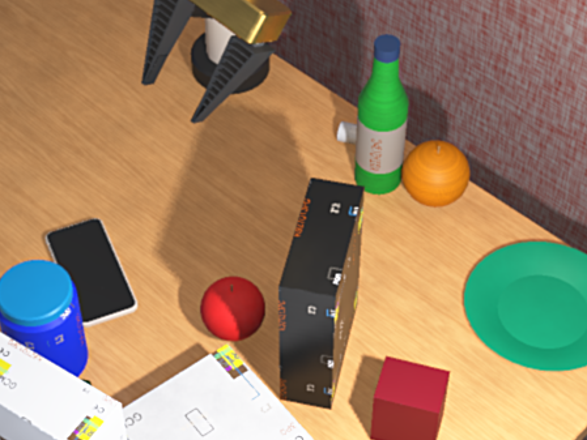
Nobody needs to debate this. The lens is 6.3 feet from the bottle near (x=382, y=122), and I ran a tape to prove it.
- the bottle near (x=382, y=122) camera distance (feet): 6.3
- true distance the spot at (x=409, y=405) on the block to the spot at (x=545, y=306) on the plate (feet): 1
